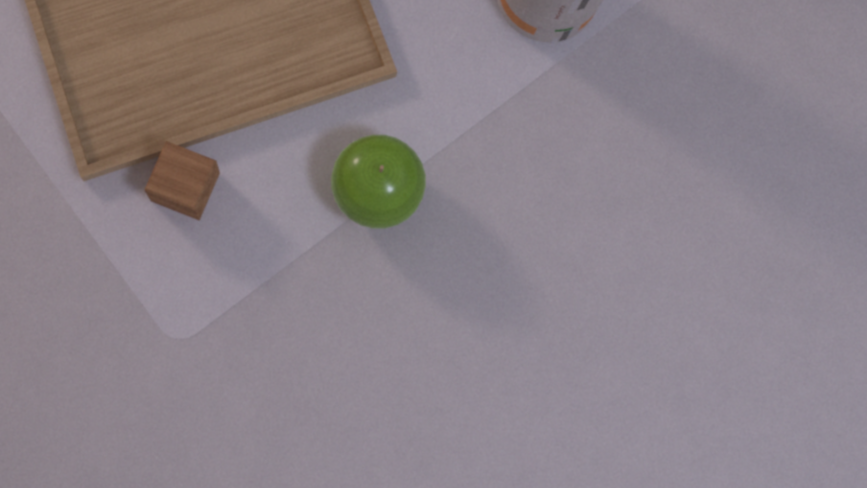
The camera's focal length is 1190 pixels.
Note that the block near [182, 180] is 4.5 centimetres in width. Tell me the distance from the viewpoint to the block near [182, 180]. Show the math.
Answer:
True size: about 4.5 cm (from the question)
Edge pixels: (153, 168), (211, 193)
Apparent size = sqrt((211 - 153)^2 + (193 - 168)^2) = 63 px
Depth = focal length * true size / apparent size = 1190 * 4.5 / 63 = 85.0 cm
